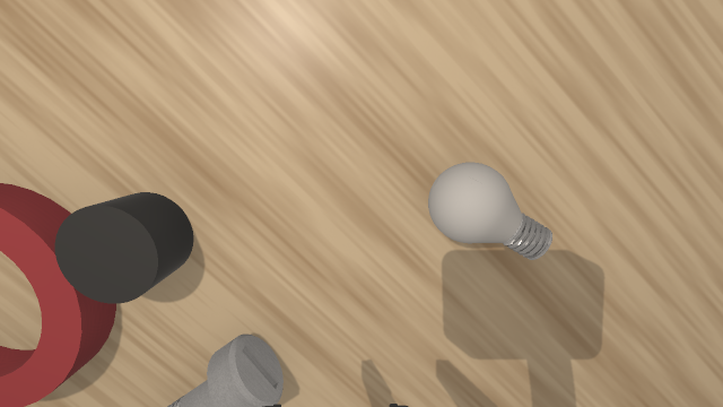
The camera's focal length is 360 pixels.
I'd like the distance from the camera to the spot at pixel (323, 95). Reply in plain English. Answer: 16.9 cm or so.
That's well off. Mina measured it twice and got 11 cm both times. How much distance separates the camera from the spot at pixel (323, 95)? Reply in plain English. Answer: The answer is 11 cm.
